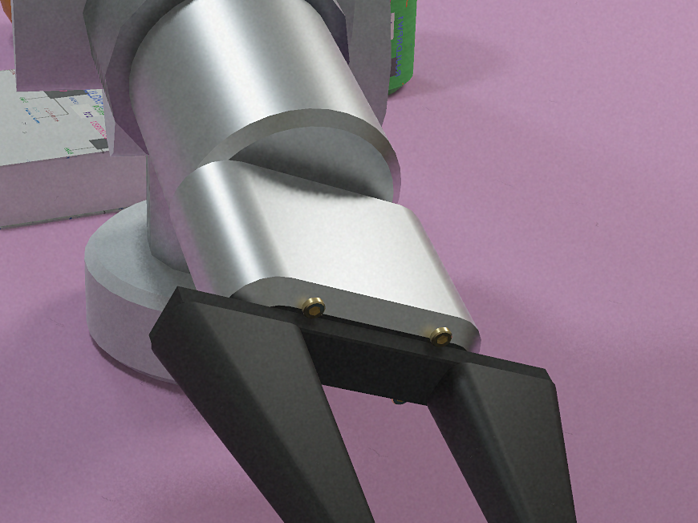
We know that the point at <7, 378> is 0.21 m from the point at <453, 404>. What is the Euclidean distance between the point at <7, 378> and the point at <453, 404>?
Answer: 0.21 m.
